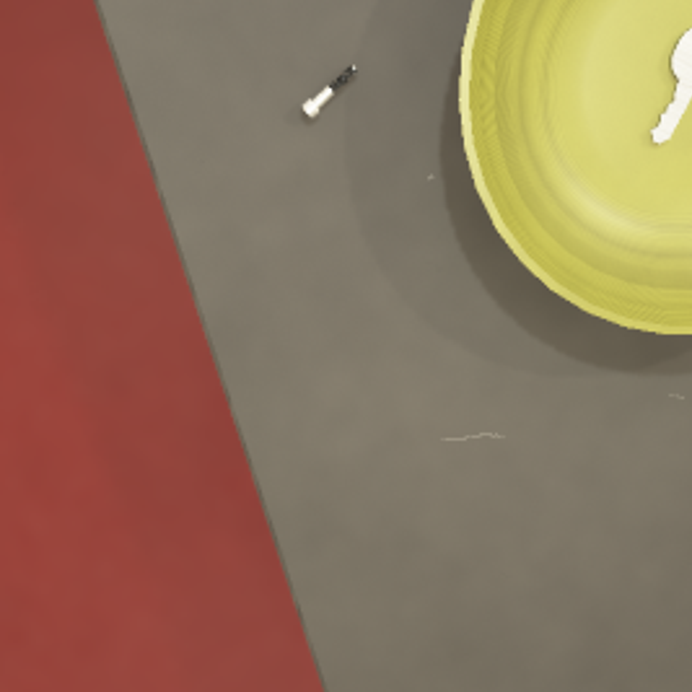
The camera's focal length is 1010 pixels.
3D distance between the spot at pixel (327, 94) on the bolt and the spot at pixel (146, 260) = 901 mm
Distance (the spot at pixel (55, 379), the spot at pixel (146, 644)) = 390 mm
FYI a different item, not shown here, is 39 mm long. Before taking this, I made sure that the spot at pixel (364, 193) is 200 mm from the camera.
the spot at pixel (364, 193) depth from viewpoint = 200 mm
